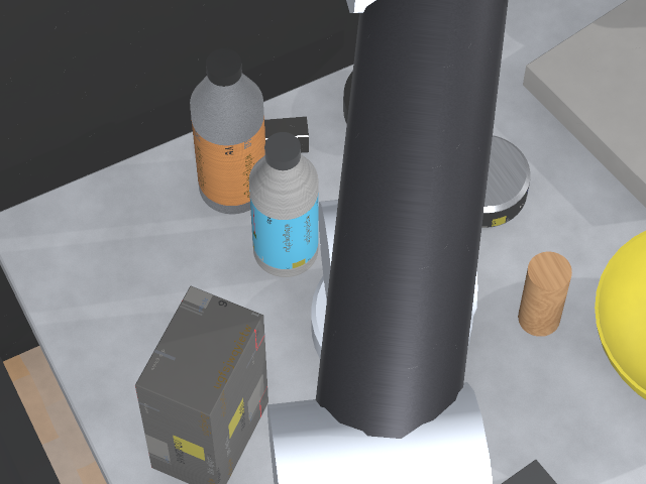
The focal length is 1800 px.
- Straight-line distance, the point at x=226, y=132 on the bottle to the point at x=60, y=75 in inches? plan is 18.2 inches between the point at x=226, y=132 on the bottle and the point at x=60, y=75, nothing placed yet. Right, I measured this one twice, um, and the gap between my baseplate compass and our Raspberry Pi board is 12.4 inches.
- About 16 inches.
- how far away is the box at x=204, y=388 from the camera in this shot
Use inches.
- About 54.5 inches.
